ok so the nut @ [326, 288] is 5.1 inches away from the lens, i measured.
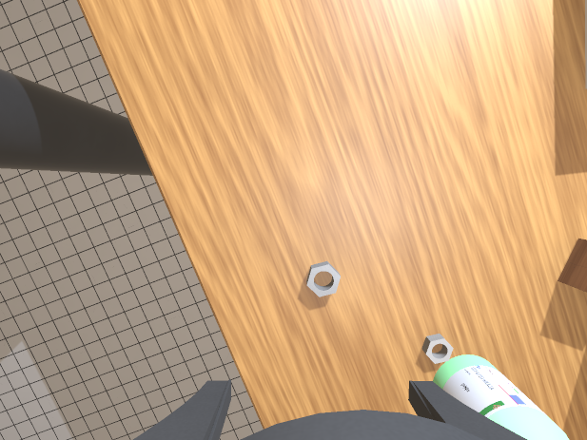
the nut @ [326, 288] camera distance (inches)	5.1
